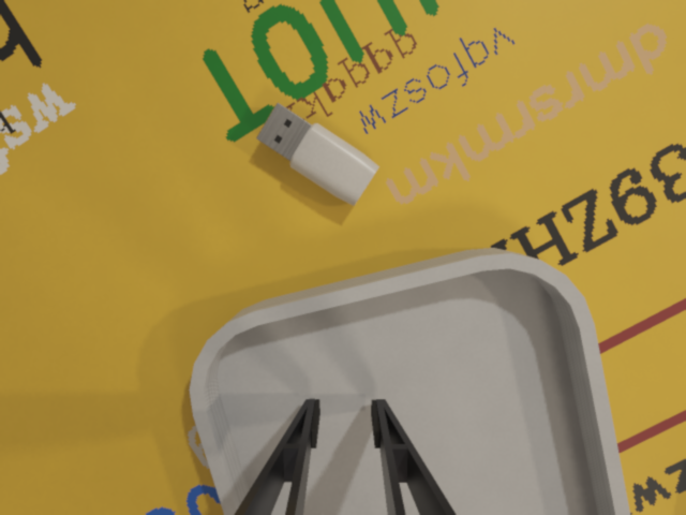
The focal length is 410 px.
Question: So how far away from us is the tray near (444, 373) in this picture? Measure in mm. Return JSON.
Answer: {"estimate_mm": 129}

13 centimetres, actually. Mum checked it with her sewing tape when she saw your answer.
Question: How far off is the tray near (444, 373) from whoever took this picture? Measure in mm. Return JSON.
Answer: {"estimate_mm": 130}

